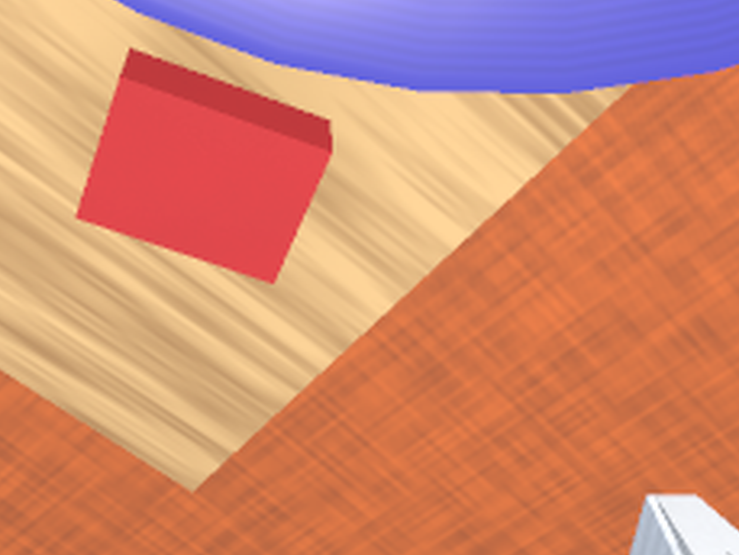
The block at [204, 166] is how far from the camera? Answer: 19.3 centimetres.
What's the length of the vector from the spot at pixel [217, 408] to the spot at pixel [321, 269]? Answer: 4 centimetres.
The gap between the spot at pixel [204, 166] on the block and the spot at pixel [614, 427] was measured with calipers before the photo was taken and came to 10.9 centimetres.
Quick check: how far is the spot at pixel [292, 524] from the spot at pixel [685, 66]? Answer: 13.2 centimetres.
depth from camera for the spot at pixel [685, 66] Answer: 18.5 centimetres.
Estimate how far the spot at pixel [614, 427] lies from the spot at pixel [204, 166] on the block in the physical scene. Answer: 10.9 centimetres.
